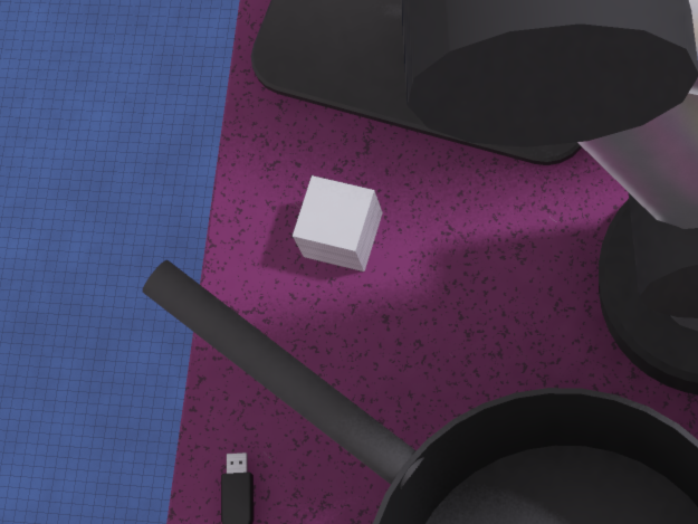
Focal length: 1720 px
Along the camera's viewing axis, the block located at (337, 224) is 101.3 cm out.
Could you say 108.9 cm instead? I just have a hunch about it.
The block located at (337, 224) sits 101.3 cm from the camera.
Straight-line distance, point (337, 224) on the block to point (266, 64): 13.4 cm.
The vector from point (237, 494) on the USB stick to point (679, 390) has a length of 26.3 cm.
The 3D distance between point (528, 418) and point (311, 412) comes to 12.2 cm.
